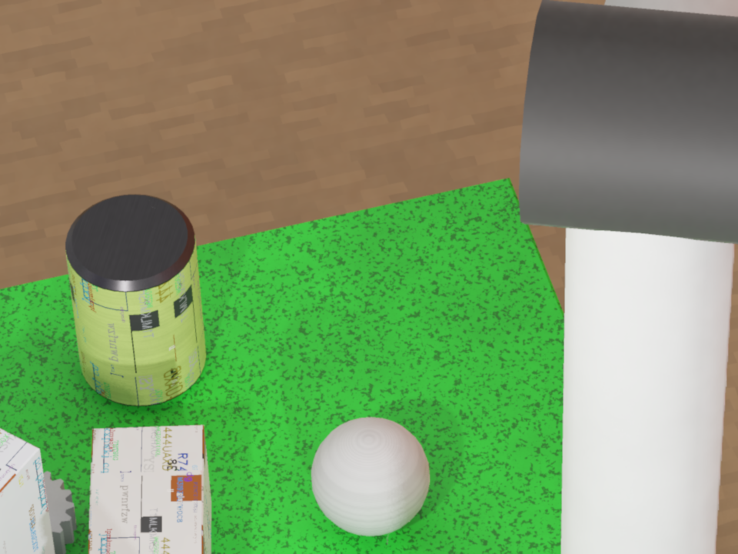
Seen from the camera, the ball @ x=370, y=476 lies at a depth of 2.2 meters.
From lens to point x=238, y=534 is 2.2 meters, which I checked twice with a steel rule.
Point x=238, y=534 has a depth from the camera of 2.2 meters.
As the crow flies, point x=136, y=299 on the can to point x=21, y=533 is 0.2 meters.
